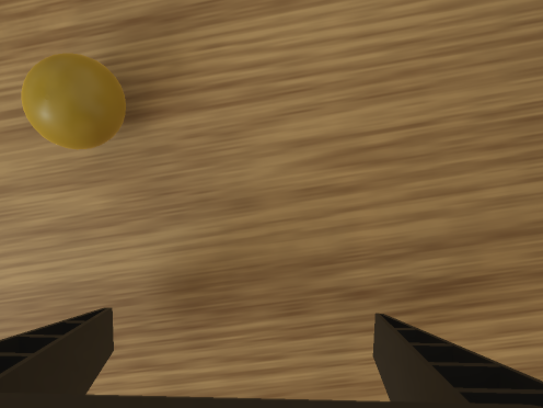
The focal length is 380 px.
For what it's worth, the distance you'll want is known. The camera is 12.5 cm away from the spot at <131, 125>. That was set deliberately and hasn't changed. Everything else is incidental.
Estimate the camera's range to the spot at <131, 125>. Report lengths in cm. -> Depth: 12.5 cm.
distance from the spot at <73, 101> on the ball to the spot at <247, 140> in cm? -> 5.1 cm
